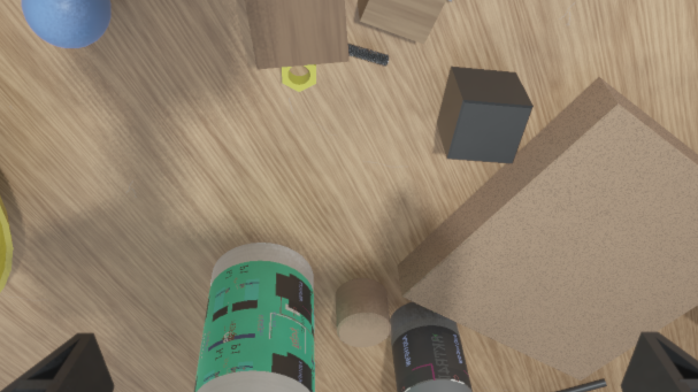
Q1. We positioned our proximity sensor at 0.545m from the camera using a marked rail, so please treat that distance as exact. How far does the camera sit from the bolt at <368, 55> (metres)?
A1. 0.298

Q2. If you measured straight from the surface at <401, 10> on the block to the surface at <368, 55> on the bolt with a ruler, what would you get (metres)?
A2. 0.032

